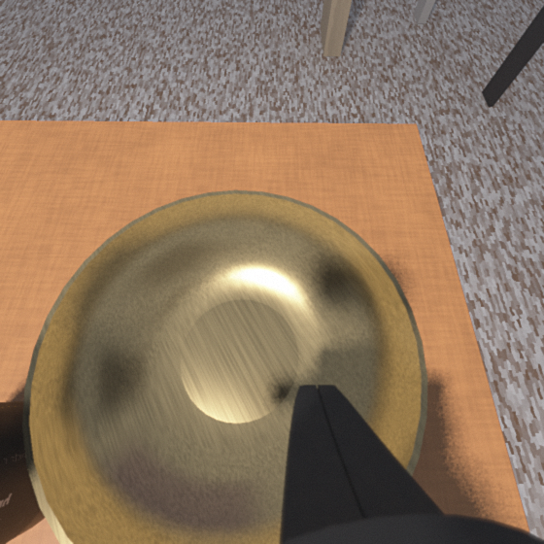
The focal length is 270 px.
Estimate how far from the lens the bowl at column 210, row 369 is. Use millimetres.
175 millimeters
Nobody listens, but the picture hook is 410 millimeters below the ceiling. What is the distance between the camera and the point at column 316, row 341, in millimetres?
181 millimeters
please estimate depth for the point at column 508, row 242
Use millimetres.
1228 millimeters
